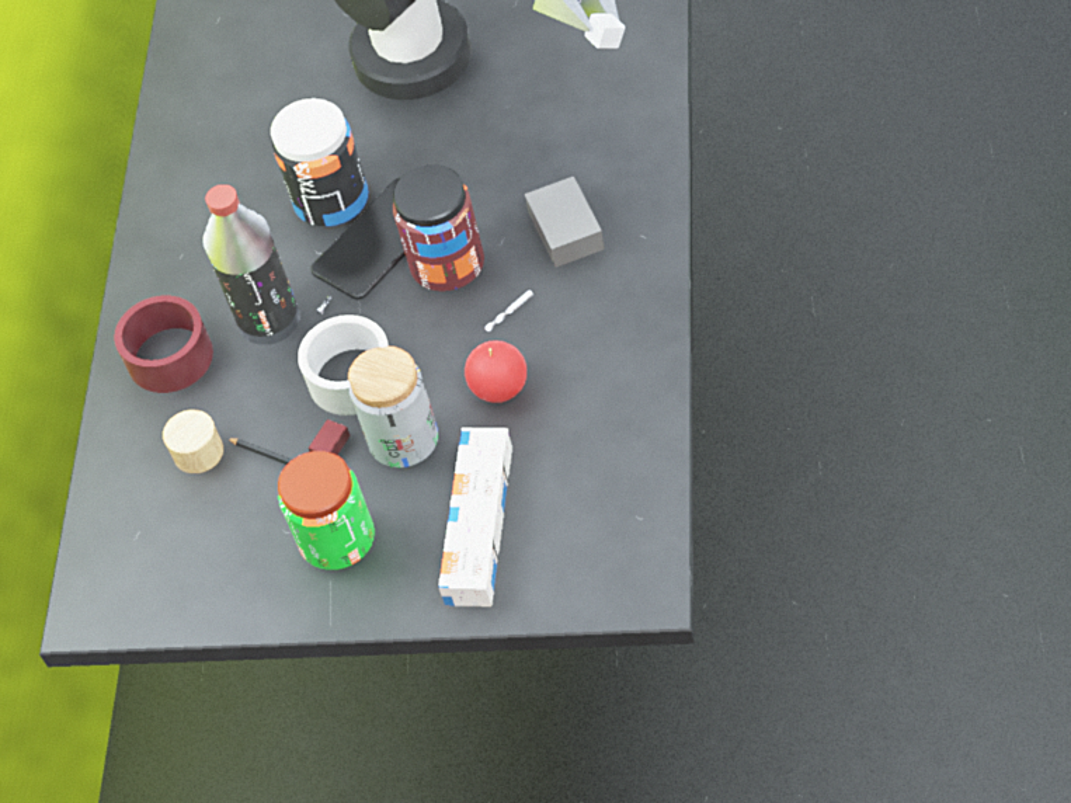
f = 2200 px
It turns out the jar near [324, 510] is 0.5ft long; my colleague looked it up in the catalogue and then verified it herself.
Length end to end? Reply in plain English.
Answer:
It's 0.5ft long.
